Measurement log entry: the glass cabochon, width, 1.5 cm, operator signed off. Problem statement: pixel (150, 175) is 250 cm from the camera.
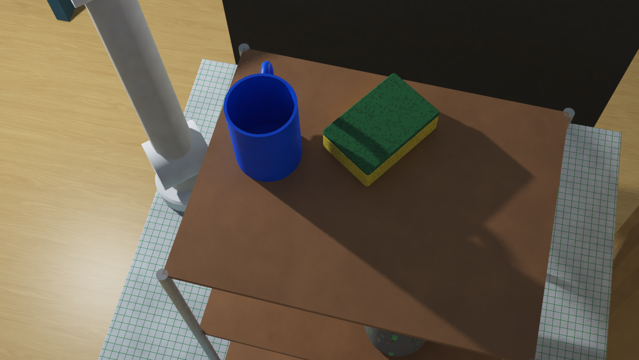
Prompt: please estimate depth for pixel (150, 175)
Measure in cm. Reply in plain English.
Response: The camera is separated from pixel (150, 175) by 250 cm.

